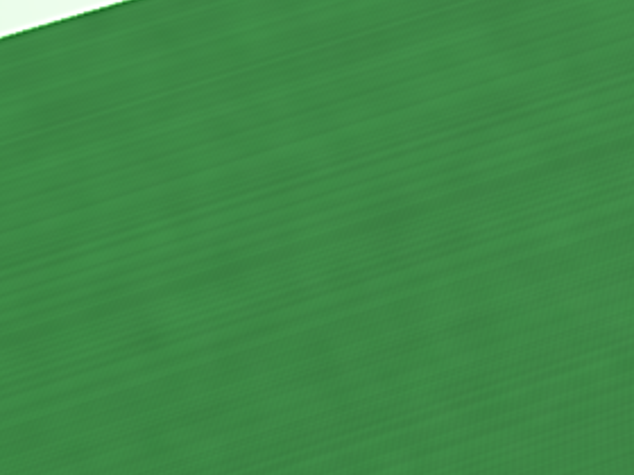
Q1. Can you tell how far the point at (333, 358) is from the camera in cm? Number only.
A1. 71.4

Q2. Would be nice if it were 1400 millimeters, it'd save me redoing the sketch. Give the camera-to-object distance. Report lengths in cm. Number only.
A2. 71.4

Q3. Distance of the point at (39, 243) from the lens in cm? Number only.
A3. 67.7

